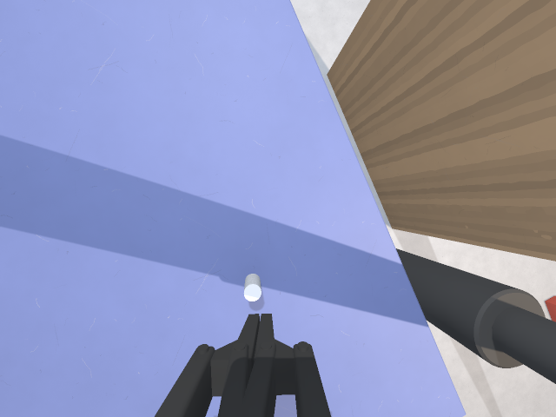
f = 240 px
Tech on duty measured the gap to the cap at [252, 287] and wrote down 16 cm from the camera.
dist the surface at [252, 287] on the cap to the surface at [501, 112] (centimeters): 40
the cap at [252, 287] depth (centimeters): 16
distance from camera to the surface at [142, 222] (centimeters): 17.3
